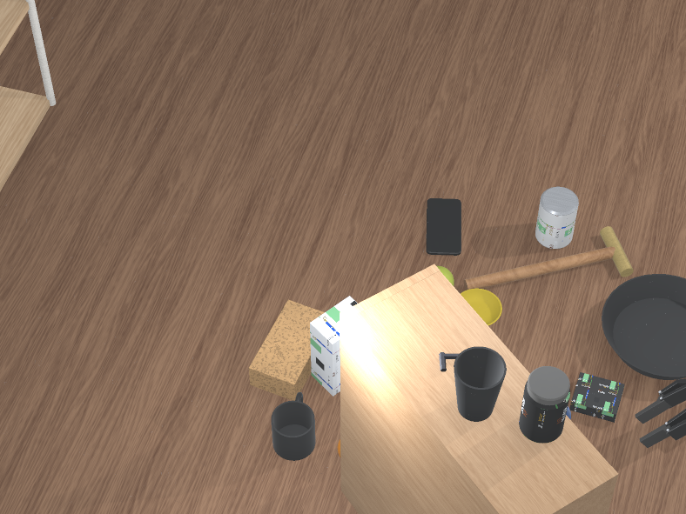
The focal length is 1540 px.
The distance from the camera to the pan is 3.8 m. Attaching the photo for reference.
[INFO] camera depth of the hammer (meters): 3.9
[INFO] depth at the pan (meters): 3.8
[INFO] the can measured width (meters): 0.1
